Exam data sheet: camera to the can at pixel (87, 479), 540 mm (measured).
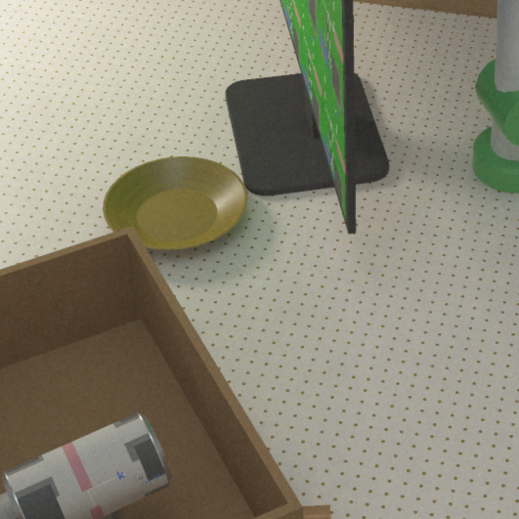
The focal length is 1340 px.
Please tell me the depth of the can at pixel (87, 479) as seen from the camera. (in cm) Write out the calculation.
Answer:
Distance from the camera = 54.0 cm, as given
Answer: 54.0 cm
